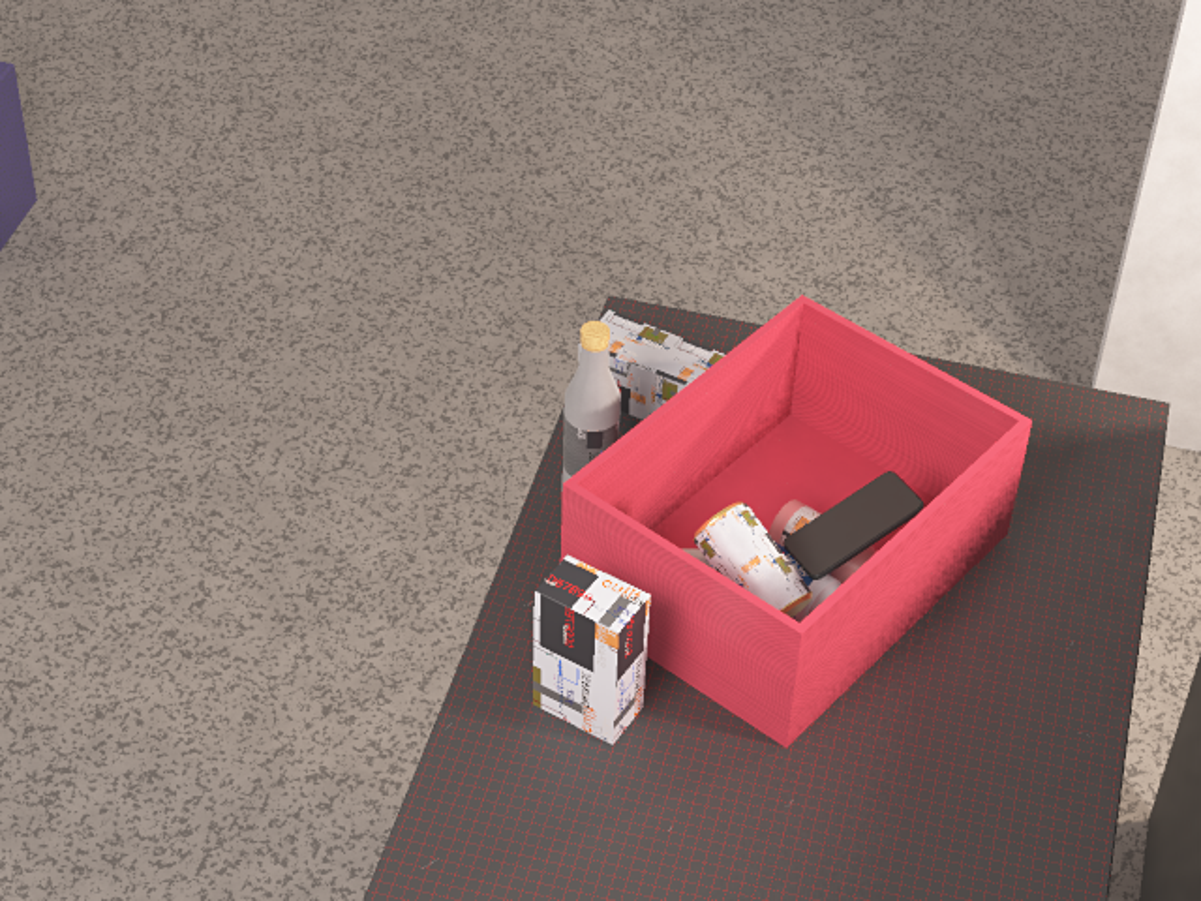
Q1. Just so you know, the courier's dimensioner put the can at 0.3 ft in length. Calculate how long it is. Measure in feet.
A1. 0.3 ft

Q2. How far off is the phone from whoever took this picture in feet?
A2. Approximately 5.9 ft

